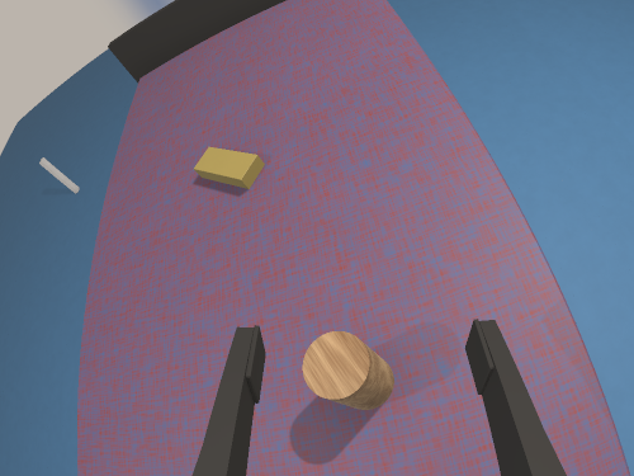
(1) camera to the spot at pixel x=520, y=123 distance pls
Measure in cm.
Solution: 138.5
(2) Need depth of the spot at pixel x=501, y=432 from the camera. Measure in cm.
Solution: 11.3
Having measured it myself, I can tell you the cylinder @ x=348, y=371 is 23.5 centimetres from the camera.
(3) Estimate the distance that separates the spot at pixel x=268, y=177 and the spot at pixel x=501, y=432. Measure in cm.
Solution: 37.9
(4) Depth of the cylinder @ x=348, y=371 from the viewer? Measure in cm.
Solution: 23.5
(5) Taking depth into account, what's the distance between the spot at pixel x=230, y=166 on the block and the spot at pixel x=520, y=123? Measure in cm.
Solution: 133.7
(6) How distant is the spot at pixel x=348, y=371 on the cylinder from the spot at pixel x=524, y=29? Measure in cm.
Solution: 205
